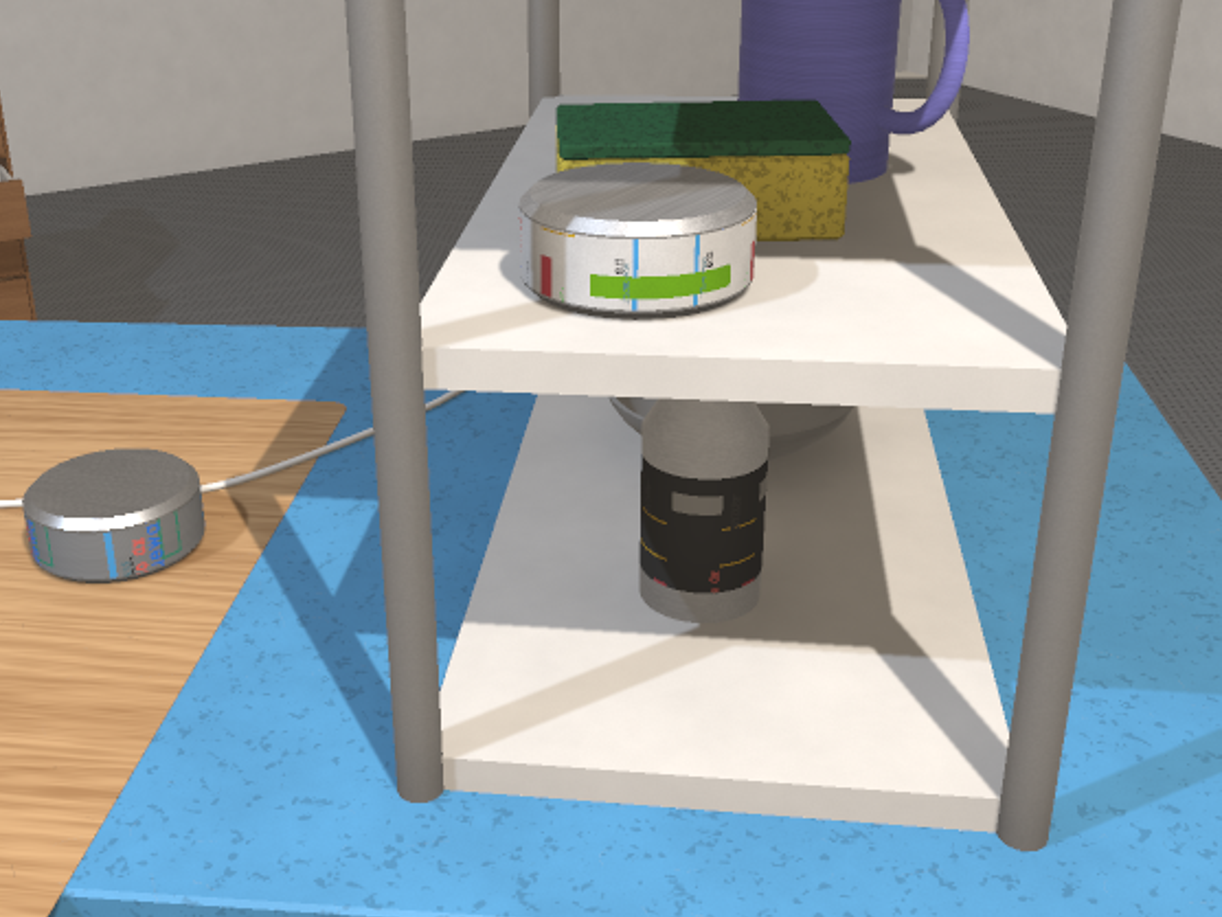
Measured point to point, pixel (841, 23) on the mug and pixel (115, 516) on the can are 39.7 cm apart.
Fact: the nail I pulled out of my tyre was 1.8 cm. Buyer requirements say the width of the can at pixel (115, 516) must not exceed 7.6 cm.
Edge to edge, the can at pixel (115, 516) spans 8.2 cm.
